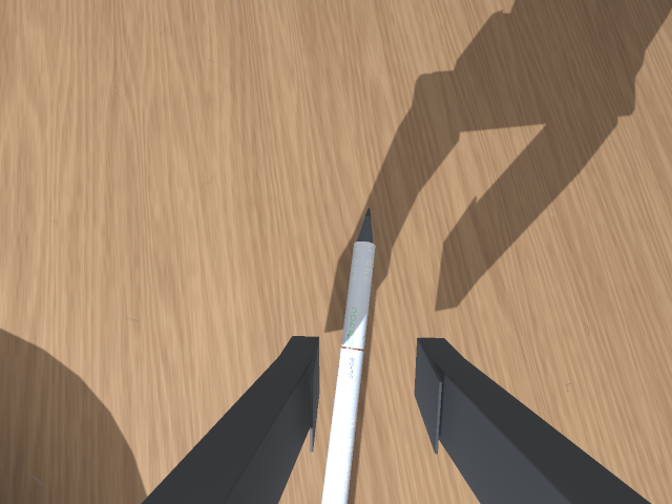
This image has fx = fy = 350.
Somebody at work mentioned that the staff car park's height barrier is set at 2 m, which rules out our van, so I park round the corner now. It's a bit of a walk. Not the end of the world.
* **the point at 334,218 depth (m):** 0.17
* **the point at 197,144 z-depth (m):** 0.17
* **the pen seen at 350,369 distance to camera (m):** 0.14
